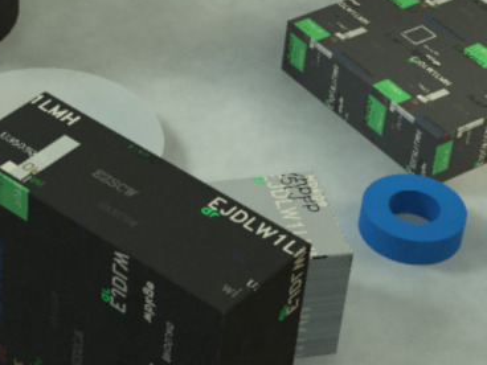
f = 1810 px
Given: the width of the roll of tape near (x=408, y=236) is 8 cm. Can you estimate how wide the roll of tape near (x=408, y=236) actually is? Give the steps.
Physical size = 8.0 cm (as stated)
So the width is 8.0 cm.
